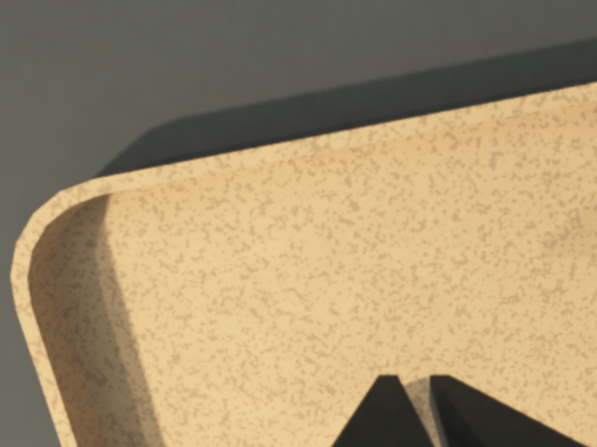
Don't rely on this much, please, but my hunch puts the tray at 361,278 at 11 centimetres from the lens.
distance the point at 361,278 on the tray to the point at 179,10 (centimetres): 14
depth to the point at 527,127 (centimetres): 22
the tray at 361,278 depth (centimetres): 23
